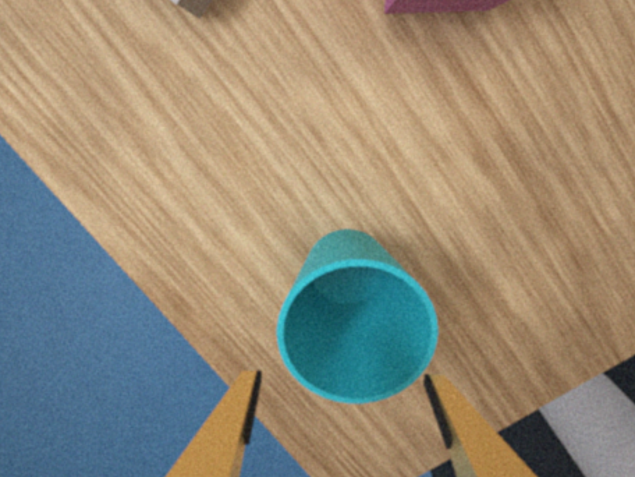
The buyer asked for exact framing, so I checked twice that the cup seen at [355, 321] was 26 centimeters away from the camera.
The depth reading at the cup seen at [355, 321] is 26 centimeters.
